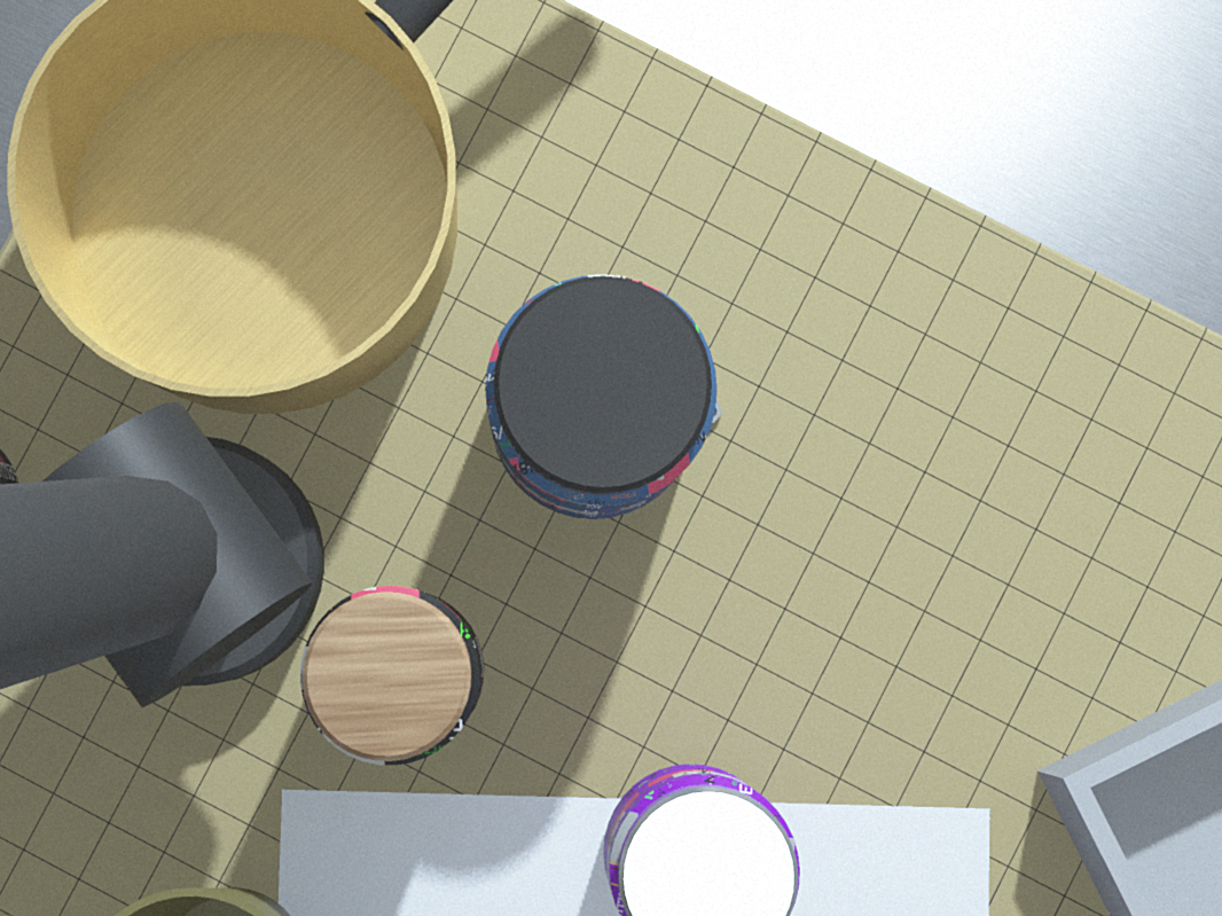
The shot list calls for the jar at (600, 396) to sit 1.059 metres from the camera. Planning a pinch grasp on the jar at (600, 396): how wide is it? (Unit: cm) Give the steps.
Depth: about 80.4 cm
Edge pixels: (512, 478), (682, 308)
Apparent size = sqrt((682 - 512)^2 + (478 - 308)^2) = 240 px
Focal length: about 2190 px
Physical size = depth * apparent size / focal length = 80.4 * 240 / 2190 = 8.8 cm
